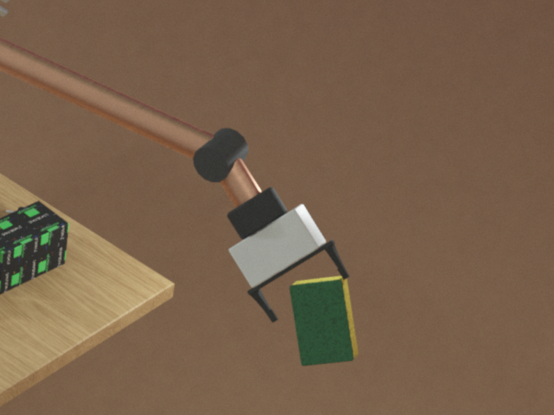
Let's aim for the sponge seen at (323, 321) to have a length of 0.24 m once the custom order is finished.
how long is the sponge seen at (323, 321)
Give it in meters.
The true length of the sponge seen at (323, 321), not its pixel size, is 0.11 m.
